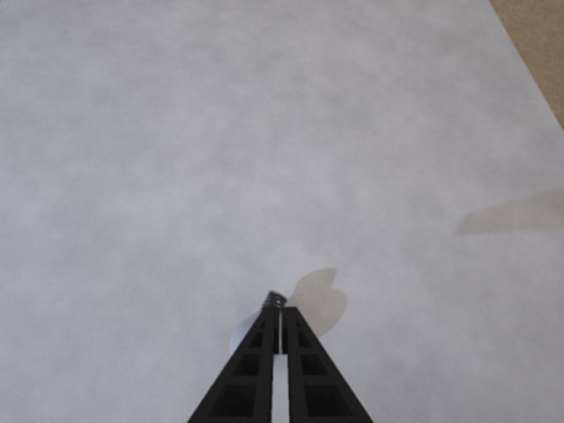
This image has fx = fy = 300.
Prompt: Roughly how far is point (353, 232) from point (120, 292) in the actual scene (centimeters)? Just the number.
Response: 17.2

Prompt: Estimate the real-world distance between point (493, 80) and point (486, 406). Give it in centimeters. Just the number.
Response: 34.8

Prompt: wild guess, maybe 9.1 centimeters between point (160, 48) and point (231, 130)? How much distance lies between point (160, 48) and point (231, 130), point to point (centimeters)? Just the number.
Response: 12.9

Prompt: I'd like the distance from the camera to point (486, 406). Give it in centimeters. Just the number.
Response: 19

